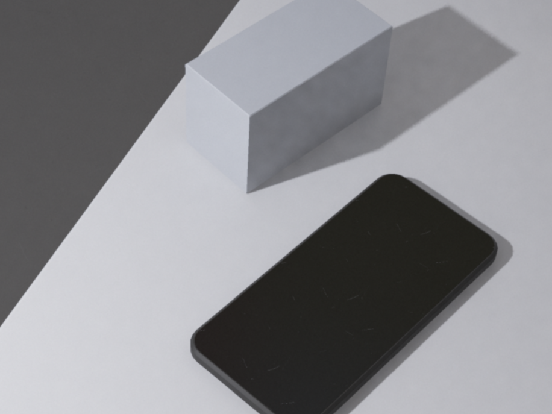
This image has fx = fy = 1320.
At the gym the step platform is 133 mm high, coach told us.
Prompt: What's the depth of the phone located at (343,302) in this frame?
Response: 637 mm.

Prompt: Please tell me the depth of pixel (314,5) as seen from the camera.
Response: That's 698 mm.

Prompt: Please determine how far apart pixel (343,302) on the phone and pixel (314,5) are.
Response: 164 mm

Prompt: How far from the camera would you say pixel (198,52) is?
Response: Somewhere near 1830 mm.

